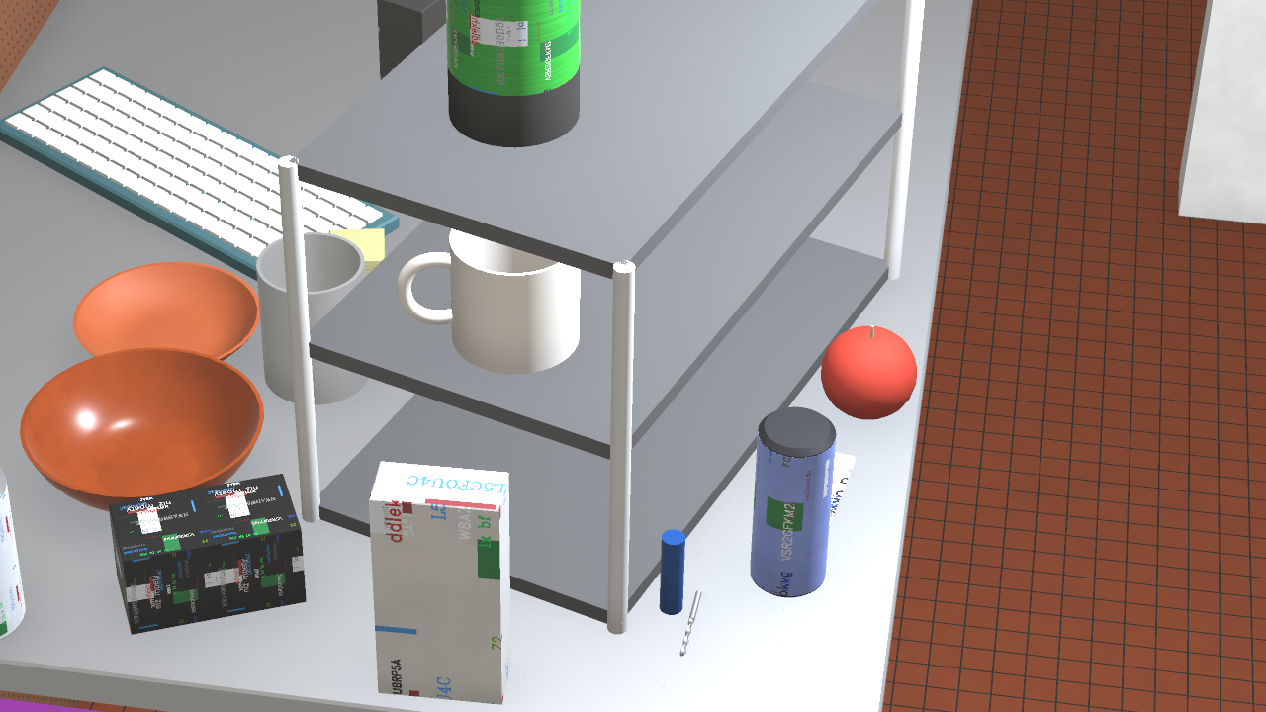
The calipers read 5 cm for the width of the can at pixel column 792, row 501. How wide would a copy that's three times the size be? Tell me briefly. Going by the figure you gave, it's 15 cm.
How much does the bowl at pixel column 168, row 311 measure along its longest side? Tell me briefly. 14 cm.
